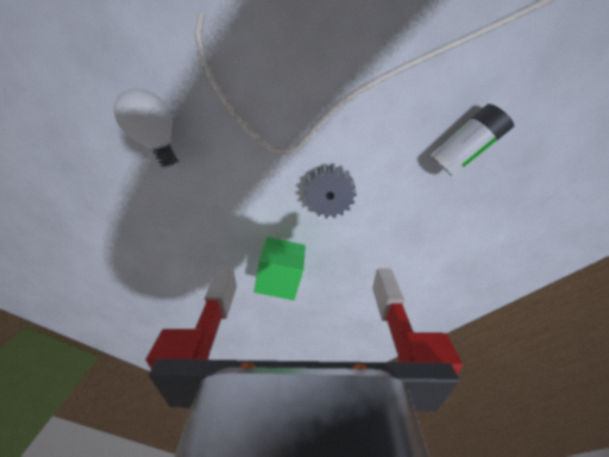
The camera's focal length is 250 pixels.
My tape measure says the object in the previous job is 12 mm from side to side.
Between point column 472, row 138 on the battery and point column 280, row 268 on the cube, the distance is 187 mm.
